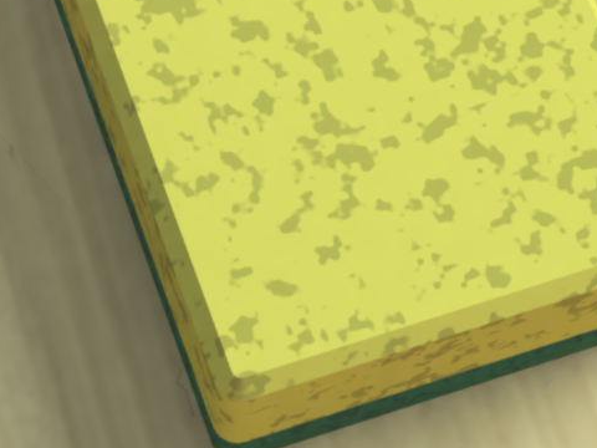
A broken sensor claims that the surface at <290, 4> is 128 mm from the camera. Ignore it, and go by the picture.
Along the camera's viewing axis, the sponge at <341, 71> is 272 mm out.
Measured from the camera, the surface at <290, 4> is 275 mm away.
